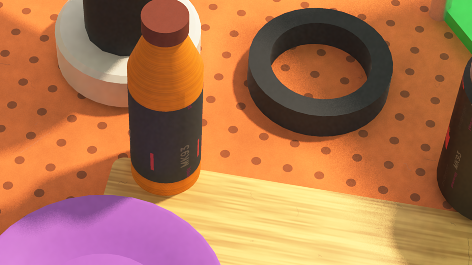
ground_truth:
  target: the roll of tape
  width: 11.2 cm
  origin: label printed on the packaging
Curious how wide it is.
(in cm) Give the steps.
Physical size = 11.2 cm (from the question)
No estimate is needed, so the answer is 11.2 cm.
